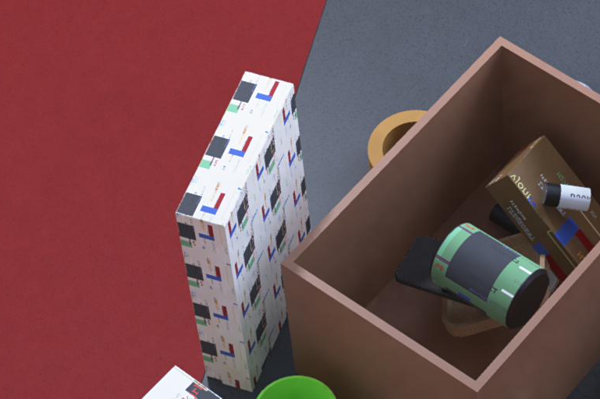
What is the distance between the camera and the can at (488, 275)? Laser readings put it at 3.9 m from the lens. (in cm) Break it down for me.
Distance: about 390.0 cm (given)
No estimate is needed, so the answer is 390.0 cm.
